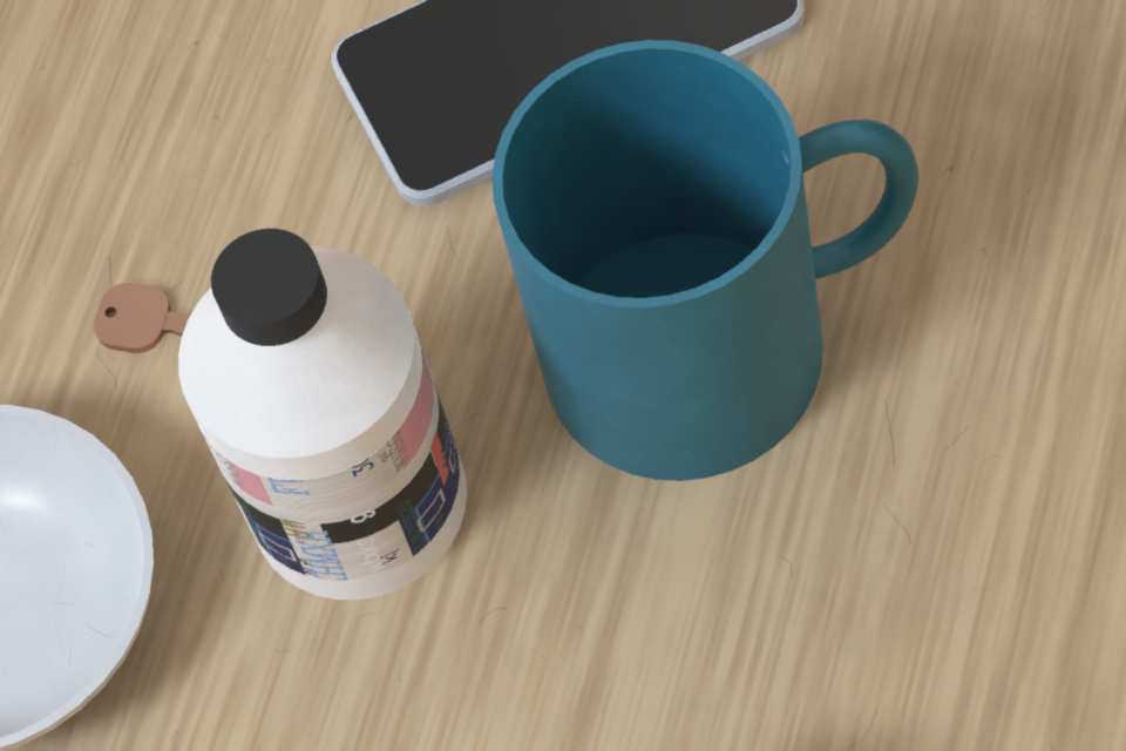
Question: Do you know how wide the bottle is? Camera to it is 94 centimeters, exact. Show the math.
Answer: Depth = 94.0 cm (from the question)
Opposite edges: (217, 462), (426, 360)
Size in the image = √((426 - 217)² + (462 - 360)²) = 233 px
Focal length ≈ 3270 px
True size = depth × size in the image / focal length = 94.0 × 233 / 3270 = 6.7 cm
